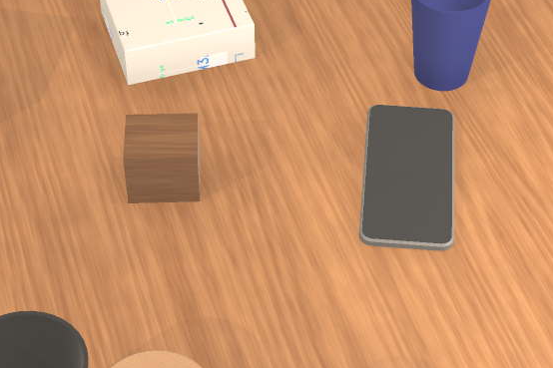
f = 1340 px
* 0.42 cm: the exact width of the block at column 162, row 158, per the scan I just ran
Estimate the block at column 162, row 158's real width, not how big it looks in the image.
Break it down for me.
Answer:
0.42 cm can't be right, so I'll go by the picture.
Depth ~ 102.9 cm
Edge pixels: (123, 159), (200, 157)
Size in the image = sqrt((200 - 123)**2 + (159 - 157)**2) = 77 px
True size = depth * size in the image / focal length = 102.9 * 77 / 1340 = 5.9 cm
